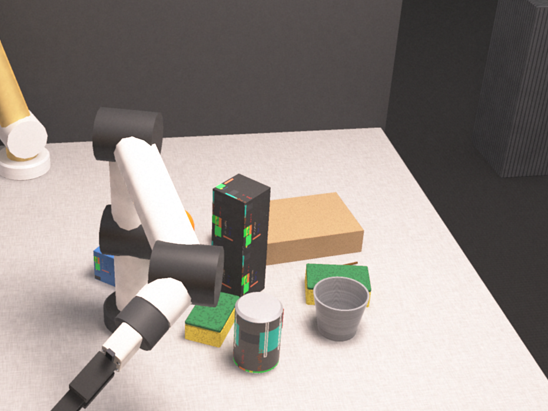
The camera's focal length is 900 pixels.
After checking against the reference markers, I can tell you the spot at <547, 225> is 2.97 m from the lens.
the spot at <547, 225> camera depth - 2.97 m
